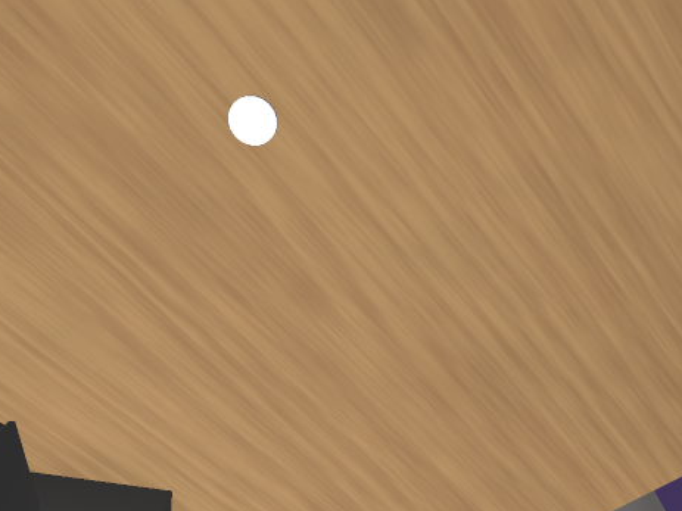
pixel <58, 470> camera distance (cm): 29.8
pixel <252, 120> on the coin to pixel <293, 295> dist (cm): 7.8
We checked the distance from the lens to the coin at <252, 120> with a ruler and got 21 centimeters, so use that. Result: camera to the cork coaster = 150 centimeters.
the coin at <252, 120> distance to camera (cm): 21
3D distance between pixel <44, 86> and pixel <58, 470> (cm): 20
